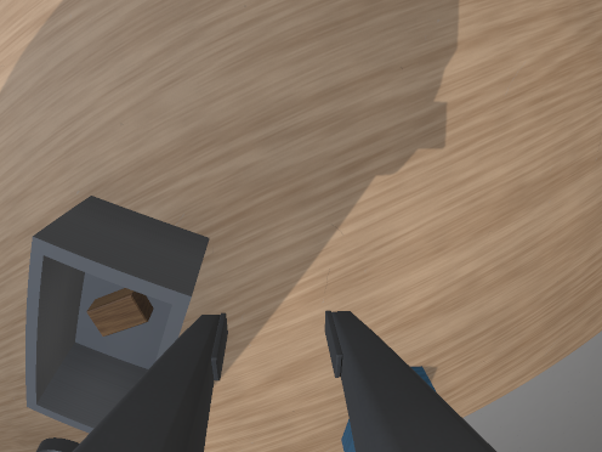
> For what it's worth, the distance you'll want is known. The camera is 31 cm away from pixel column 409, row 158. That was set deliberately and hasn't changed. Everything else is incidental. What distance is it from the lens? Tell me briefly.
31 cm from the camera.
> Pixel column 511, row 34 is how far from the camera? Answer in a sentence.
That's 28.2 cm.
